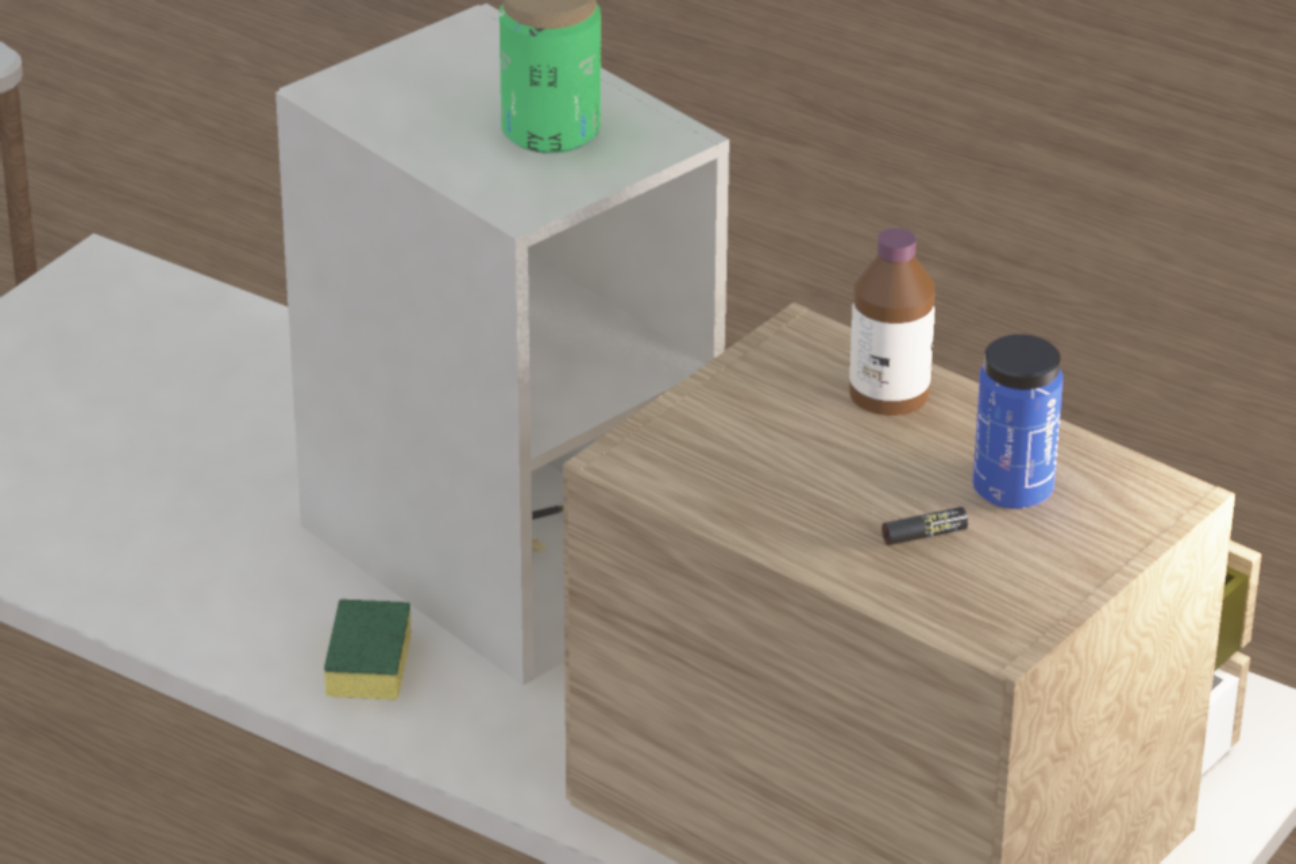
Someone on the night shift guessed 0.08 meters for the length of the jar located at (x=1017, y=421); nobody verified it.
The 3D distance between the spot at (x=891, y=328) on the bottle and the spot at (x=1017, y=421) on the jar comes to 0.16 meters.
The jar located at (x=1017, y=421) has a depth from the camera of 2.92 meters.
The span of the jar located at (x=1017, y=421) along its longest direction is 0.14 meters.
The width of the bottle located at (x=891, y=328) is 0.06 meters.
